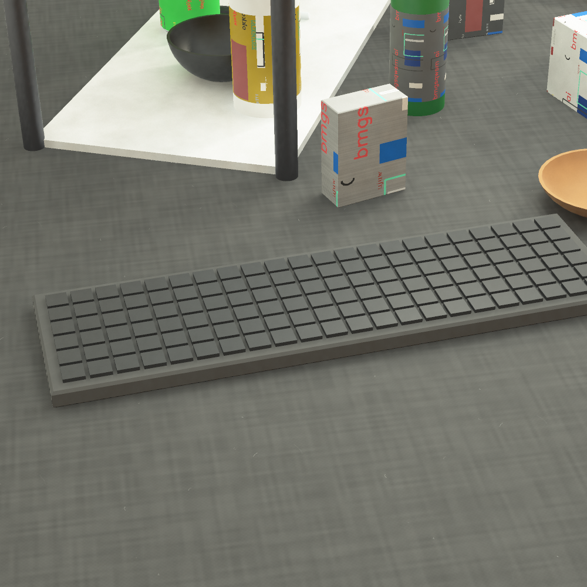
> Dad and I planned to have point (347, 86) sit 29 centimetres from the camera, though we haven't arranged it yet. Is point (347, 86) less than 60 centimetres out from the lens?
No
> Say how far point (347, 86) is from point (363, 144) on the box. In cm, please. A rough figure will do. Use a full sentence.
As the crow flies, point (363, 144) on the box to point (347, 86) is 24 centimetres.
